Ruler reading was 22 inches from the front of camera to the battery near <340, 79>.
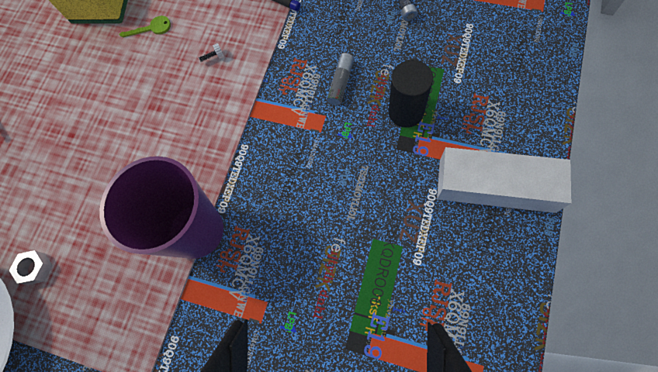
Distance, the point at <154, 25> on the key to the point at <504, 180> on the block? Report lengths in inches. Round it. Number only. 20
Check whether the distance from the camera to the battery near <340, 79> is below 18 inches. No.
